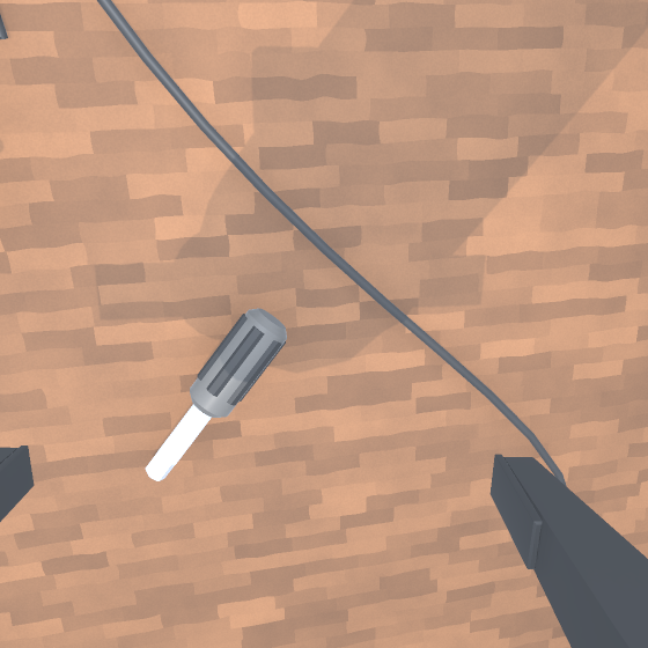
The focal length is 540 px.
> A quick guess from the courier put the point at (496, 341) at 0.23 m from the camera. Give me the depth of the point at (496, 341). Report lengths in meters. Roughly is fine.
0.25 m
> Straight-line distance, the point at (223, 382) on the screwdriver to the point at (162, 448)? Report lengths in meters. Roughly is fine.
0.04 m
